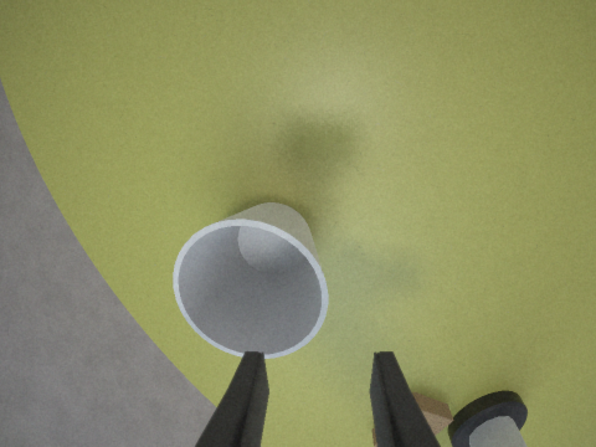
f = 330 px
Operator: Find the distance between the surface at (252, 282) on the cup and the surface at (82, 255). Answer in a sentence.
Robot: The distance is about 60.8cm.
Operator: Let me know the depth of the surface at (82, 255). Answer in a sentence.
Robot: That's 62.7cm.
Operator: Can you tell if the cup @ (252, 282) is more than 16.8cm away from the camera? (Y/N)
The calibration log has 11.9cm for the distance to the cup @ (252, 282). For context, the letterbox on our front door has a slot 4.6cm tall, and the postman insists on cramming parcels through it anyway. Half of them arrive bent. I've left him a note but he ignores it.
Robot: N
